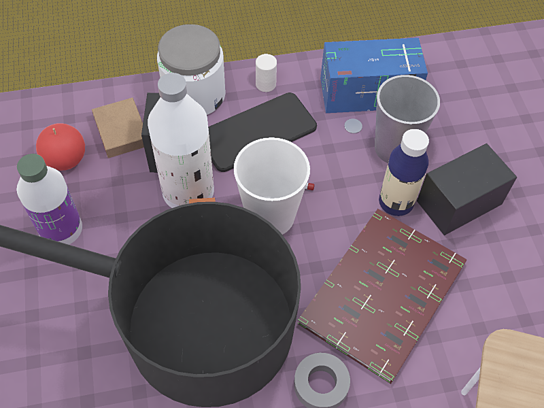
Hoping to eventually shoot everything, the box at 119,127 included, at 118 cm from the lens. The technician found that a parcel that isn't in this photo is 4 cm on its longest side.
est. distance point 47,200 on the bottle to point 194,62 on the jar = 26 cm.
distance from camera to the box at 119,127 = 97 cm.
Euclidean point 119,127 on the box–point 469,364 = 54 cm.
